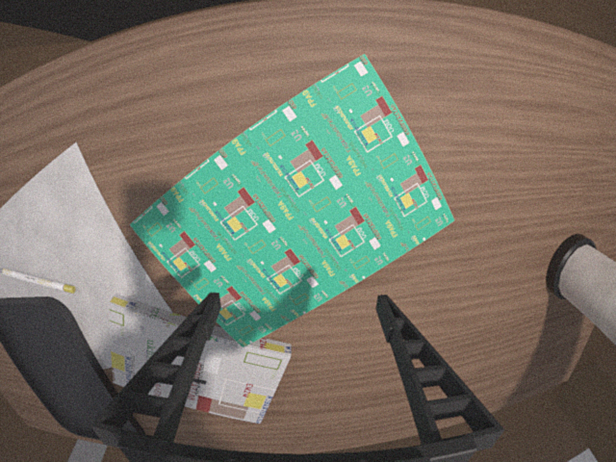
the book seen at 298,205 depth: 25 centimetres.
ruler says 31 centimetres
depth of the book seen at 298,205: 31 centimetres.
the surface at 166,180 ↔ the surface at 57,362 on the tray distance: 42 centimetres.
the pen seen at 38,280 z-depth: 34.7 centimetres.
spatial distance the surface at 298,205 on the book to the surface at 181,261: 14 centimetres.
